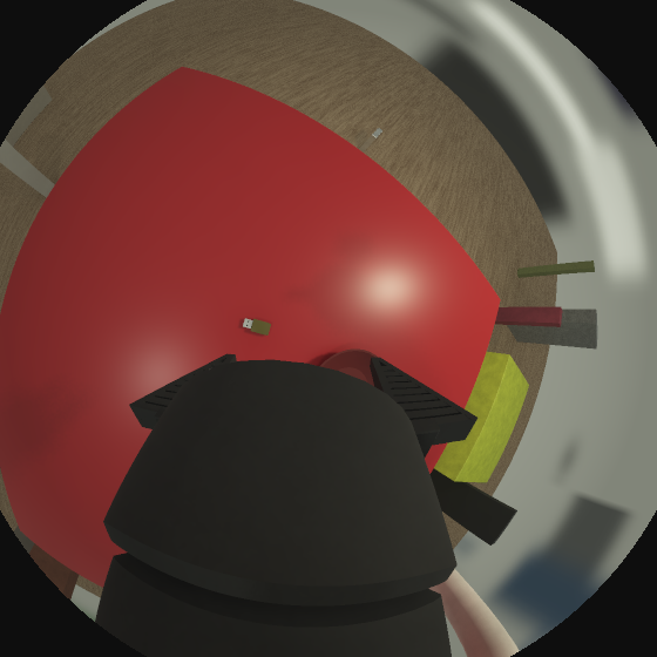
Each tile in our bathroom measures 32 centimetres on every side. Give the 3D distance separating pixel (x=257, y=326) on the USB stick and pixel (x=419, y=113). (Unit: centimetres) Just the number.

284

